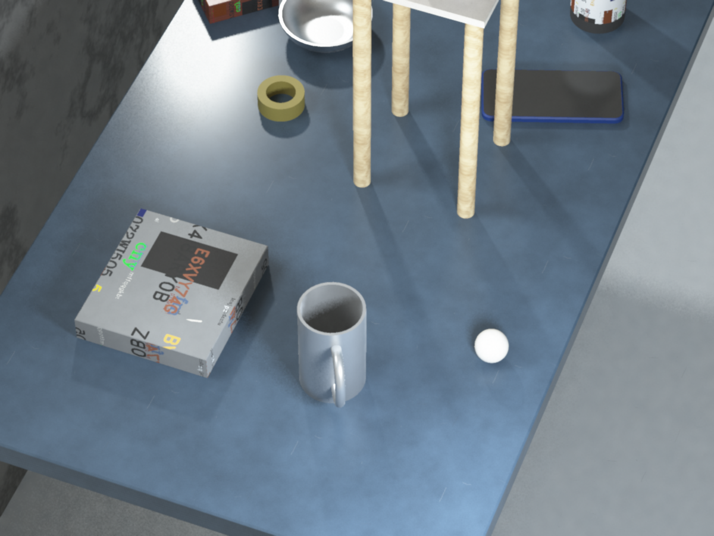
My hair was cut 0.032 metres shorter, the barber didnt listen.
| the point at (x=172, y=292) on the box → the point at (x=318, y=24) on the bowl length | 0.4 metres. |
